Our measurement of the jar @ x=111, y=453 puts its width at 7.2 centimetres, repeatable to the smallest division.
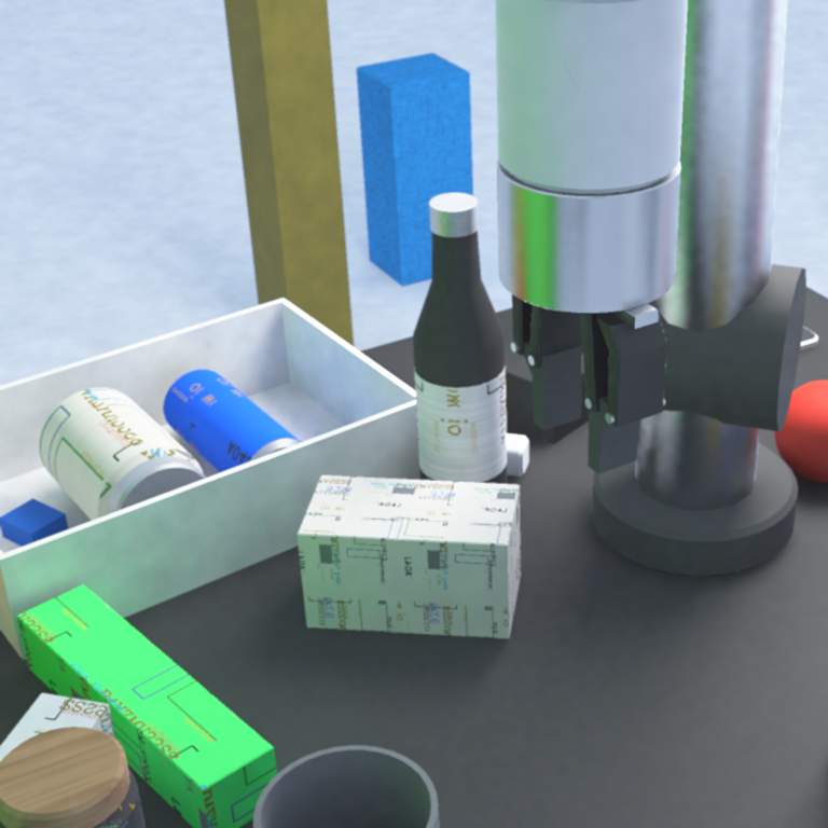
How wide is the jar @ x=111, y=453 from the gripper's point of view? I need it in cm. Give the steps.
Physical size = 7.2 cm (given)
Answer: 7.2 cm
